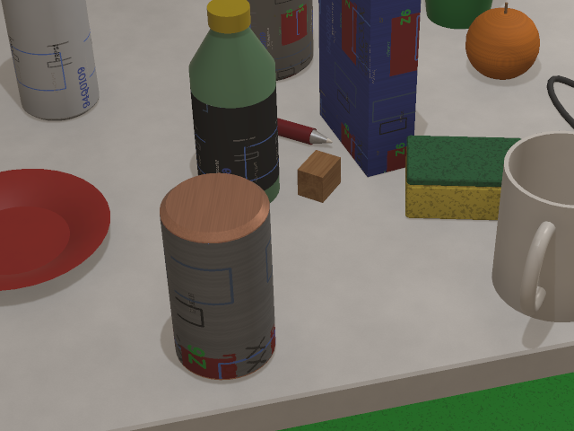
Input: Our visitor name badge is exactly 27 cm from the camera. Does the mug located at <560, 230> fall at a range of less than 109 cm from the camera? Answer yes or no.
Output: Yes
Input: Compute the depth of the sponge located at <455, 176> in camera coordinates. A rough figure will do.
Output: 87 cm
